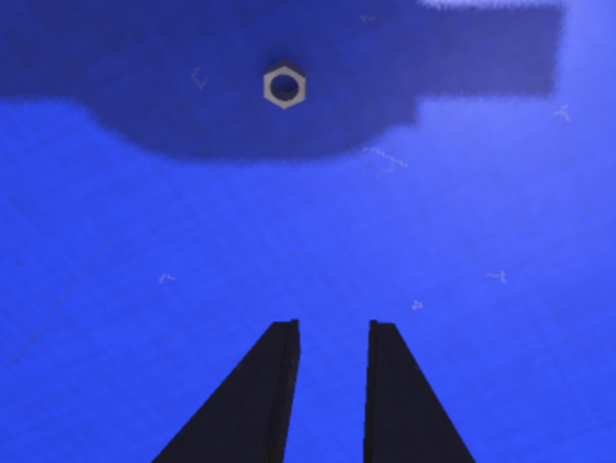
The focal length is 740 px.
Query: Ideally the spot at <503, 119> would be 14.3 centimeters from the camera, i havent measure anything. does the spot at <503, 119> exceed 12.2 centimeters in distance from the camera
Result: yes
